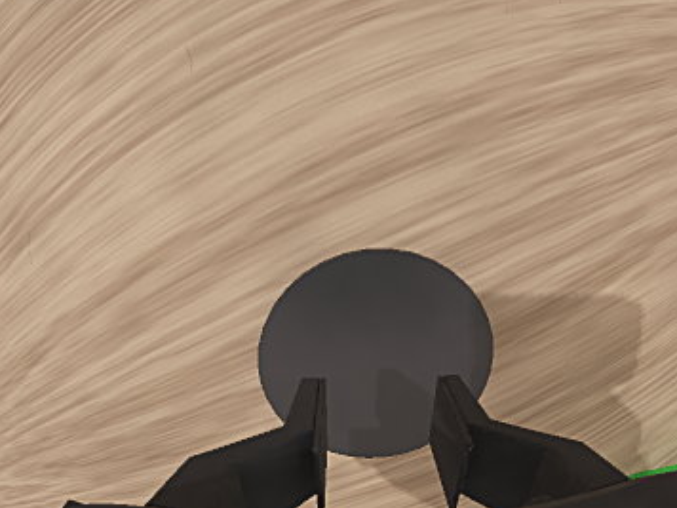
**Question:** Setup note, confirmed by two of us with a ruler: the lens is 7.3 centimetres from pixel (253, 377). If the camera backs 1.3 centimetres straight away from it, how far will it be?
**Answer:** That would be 8.6 centimetres.

